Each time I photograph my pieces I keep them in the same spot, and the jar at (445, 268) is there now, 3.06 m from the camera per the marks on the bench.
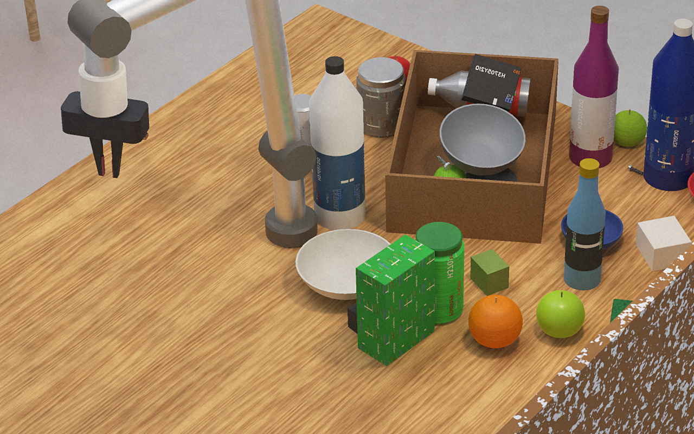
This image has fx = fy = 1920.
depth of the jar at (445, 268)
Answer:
3.06 m.
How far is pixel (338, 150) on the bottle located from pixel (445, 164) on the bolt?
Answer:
0.22 m.
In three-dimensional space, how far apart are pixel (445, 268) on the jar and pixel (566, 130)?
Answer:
0.61 m.
